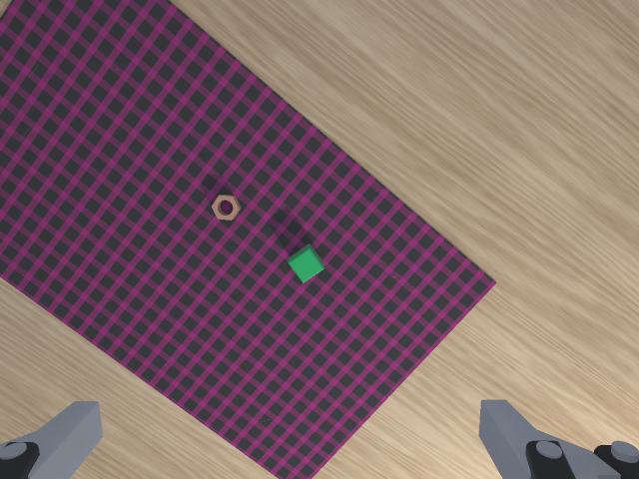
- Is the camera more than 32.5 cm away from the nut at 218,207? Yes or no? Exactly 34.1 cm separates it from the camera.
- yes
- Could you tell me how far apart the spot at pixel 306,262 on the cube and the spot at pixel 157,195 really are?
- roughly 13.5 cm
